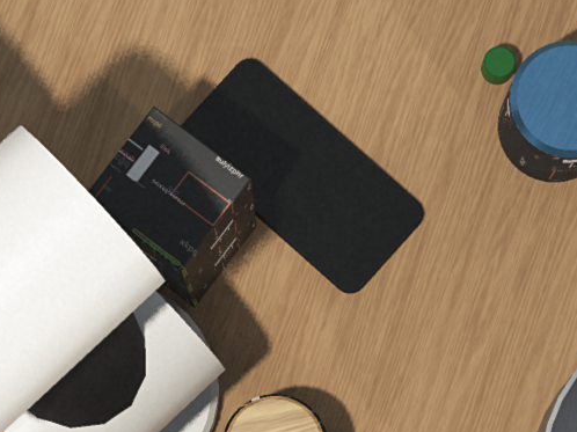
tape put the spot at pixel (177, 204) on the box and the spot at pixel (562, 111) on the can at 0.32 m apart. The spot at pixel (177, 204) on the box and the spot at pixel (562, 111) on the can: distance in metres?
0.32 m
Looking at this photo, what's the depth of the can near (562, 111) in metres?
Around 2.02 m
